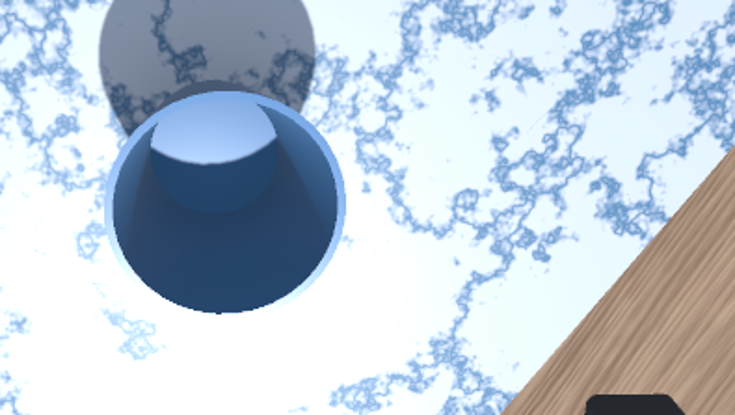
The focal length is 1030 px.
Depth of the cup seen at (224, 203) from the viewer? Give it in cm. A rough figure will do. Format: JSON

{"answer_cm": 44}

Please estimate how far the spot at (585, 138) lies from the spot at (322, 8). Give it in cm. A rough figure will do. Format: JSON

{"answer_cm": 13}

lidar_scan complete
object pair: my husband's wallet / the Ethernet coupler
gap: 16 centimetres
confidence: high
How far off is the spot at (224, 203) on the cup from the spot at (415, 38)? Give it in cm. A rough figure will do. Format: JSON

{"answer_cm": 11}

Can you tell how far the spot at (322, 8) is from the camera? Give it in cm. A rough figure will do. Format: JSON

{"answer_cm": 43}

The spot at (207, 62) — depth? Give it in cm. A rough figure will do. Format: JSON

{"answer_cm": 42}

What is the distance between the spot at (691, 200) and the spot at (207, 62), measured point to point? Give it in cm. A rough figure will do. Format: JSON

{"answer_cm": 22}

